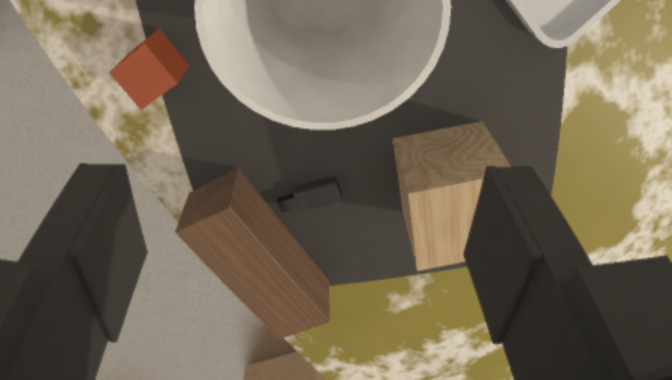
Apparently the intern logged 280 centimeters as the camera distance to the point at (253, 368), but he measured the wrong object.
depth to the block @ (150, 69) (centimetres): 22
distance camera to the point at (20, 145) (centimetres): 132
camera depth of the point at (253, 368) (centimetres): 196
